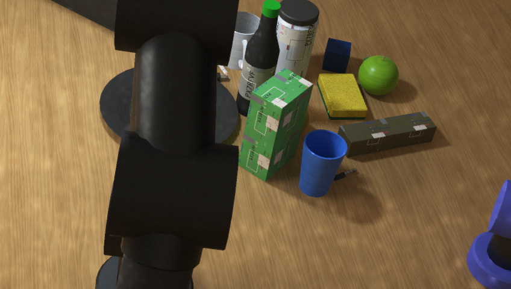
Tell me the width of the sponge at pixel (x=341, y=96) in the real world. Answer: 0.08 metres.
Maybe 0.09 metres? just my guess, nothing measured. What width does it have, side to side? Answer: 0.08 metres.
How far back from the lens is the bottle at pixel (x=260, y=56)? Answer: 1.63 metres.
